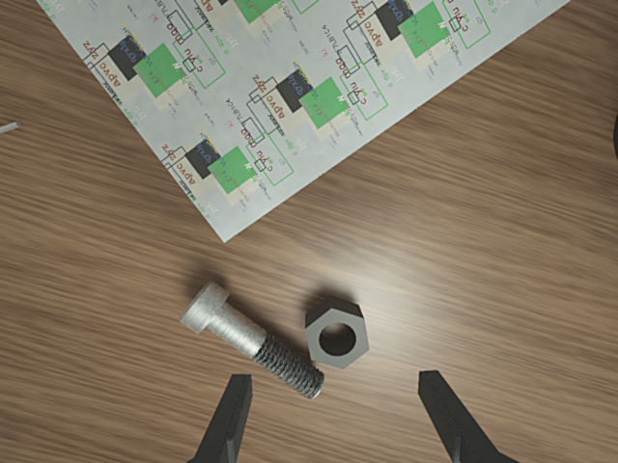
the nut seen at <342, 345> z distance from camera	201 millimeters.
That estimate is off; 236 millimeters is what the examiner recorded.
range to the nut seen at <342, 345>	236 millimeters.
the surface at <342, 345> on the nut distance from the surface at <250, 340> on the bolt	74 millimeters.
